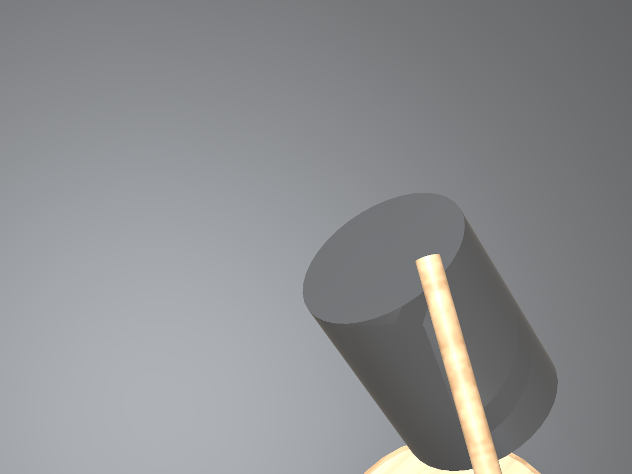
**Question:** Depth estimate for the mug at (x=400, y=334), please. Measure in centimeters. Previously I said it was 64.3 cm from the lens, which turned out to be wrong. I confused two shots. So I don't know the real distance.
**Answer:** Looks like 51.1 cm.

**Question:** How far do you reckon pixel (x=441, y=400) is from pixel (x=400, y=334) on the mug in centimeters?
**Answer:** I get 4 cm.

